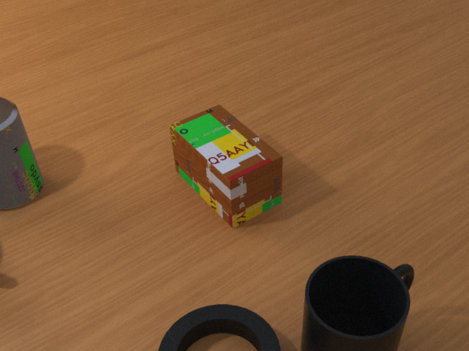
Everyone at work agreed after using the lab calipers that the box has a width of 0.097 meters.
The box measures 0.097 meters across.
